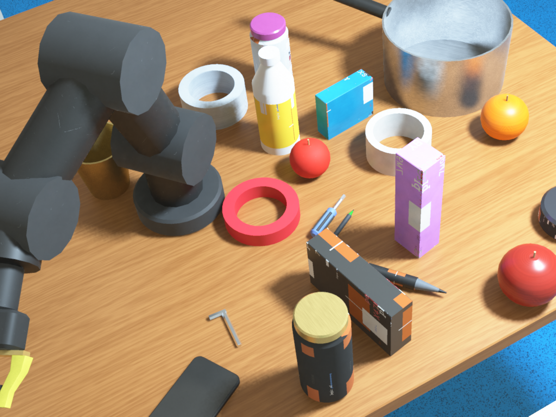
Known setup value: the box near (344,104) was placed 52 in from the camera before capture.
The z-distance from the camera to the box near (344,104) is 52 in.
